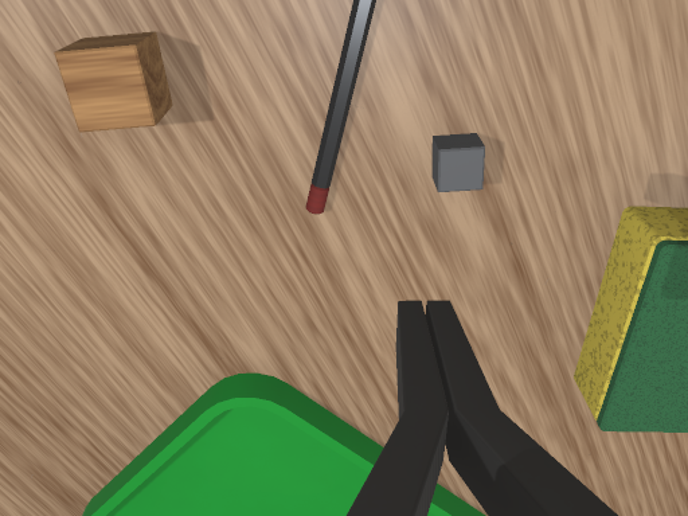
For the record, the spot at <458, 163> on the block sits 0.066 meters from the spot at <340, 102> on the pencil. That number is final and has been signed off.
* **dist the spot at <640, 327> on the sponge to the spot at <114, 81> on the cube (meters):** 0.289
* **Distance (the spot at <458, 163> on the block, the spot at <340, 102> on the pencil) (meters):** 0.066
